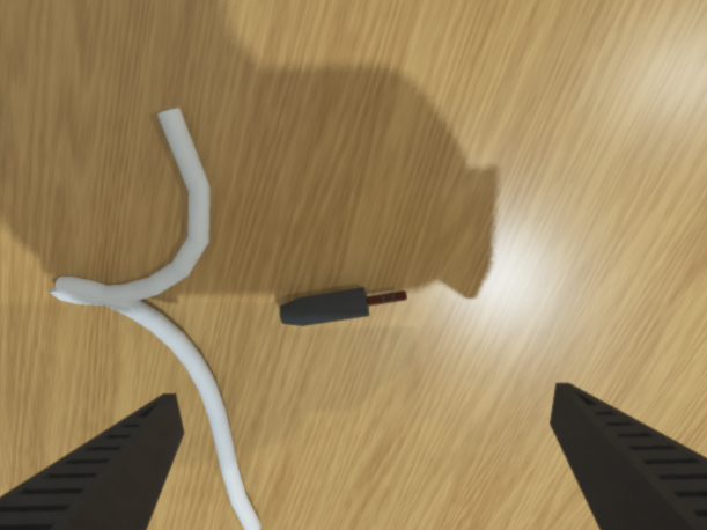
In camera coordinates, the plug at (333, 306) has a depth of 0.148 m.
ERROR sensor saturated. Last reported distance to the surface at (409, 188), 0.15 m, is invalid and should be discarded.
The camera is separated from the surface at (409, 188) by 0.144 m.
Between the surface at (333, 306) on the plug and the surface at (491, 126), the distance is 0.077 m.
